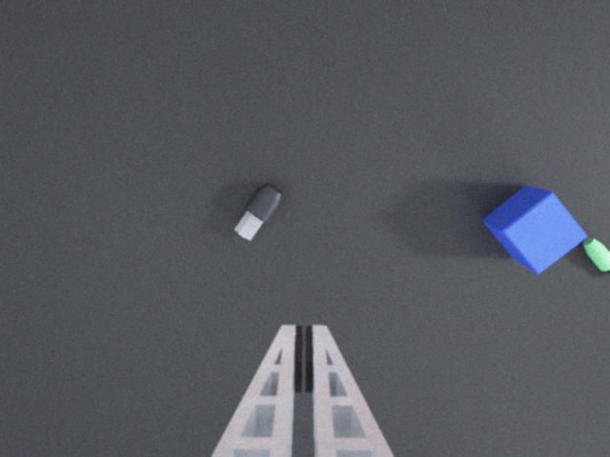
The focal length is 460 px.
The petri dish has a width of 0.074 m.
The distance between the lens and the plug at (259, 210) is 0.272 m.
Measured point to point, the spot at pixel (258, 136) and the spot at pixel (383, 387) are 0.182 m apart.
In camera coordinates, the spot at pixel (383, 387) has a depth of 0.308 m.
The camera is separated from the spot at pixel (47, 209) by 0.29 m.
